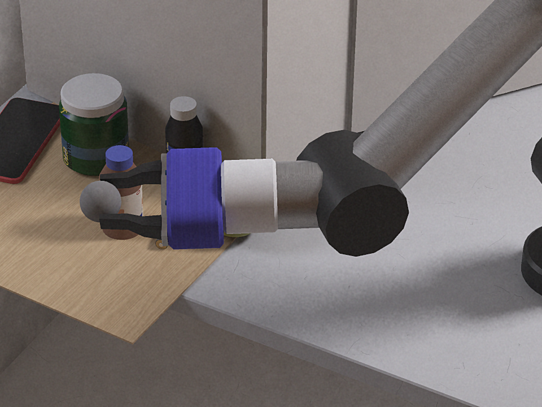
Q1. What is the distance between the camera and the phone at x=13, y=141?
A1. 2.2m

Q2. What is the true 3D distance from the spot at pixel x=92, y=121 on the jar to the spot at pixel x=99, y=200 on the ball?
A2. 0.39m

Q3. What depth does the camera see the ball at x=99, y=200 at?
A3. 1.73m

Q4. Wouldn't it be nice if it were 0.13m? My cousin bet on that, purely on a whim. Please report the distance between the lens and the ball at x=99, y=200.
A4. 1.73m

